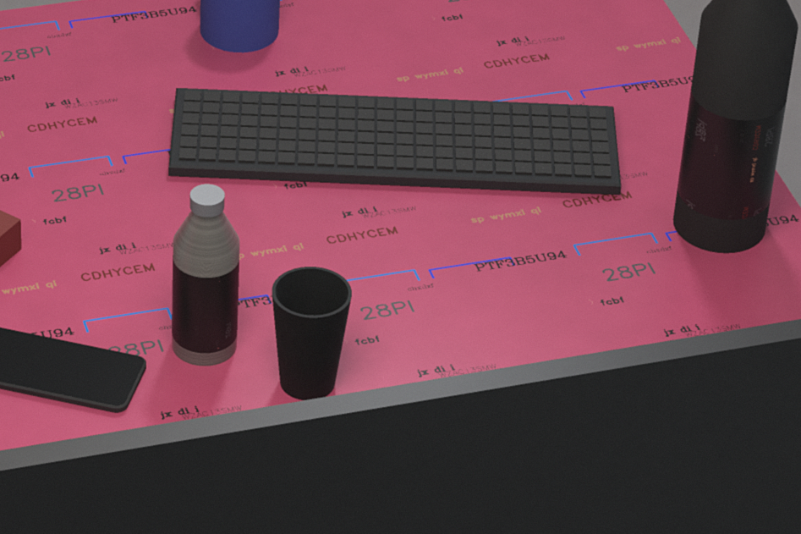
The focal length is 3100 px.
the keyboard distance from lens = 3.01m.
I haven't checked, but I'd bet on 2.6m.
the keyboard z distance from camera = 3.01m.
